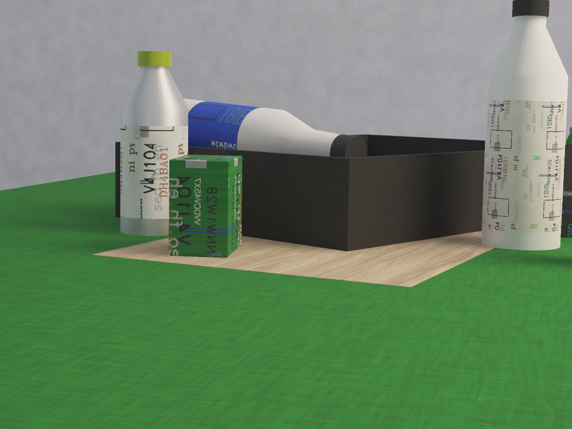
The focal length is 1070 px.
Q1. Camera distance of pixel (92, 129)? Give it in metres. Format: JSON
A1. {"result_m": 3.792}

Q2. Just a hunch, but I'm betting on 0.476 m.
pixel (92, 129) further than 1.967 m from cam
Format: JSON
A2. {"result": true}

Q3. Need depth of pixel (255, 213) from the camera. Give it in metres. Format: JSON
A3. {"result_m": 0.928}

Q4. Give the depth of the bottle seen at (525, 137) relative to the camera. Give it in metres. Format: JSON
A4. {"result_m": 0.875}

